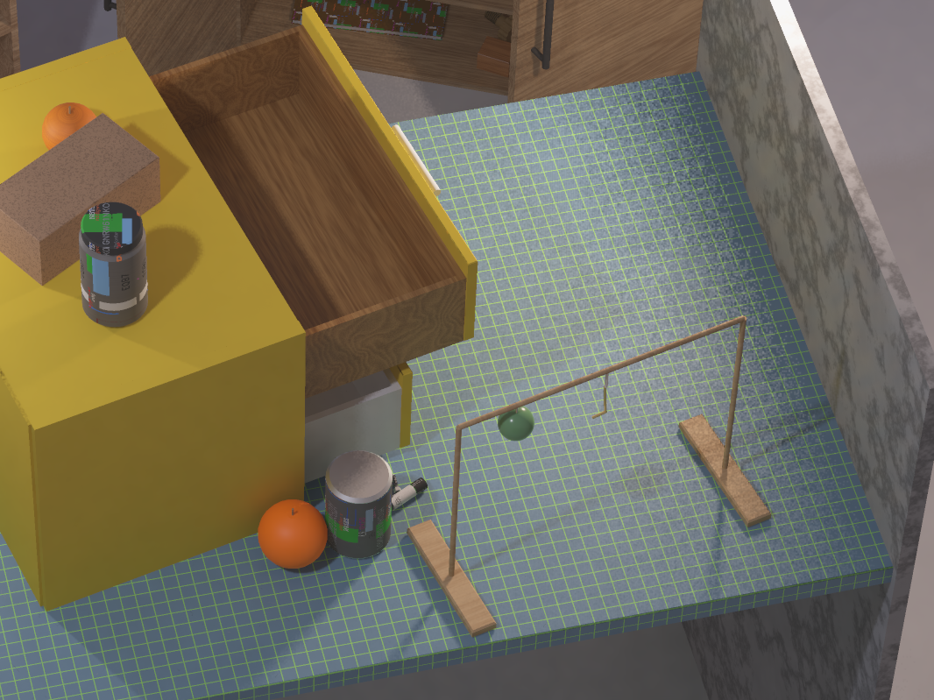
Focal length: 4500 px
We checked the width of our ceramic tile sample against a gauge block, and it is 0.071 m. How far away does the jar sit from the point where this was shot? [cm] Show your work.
Actual size ≈ 7.0 cm
Edges: (79, 265), (146, 263)
Size in pixels = √((146 - 79)² + (265 - 263)²) = 67 px
Distance from the camera = focal length × actual size / size in pixels = 4500 × 7.0 / 67 = 470.1 cm
